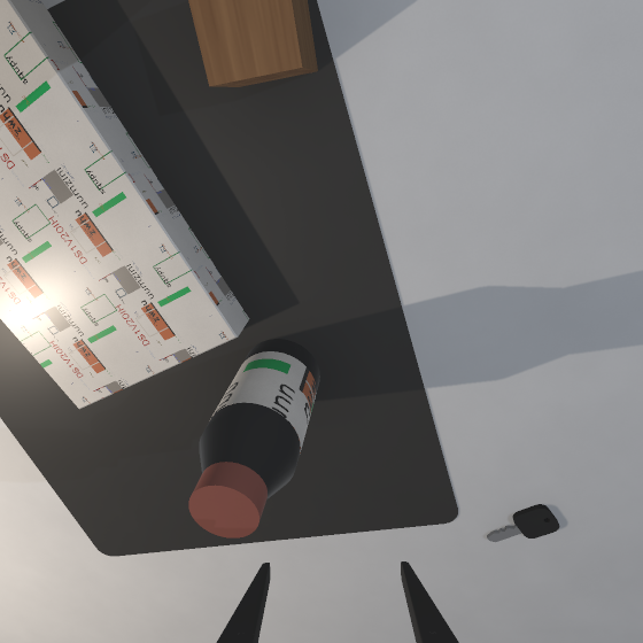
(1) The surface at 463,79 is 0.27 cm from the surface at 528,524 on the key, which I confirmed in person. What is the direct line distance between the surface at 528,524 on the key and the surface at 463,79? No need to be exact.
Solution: About 0.27 m, going by the photo. Is 0.27 cm a typo?
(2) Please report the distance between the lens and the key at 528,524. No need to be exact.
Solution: 0.3 m
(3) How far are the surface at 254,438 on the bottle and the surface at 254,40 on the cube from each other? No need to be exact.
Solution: 0.16 m
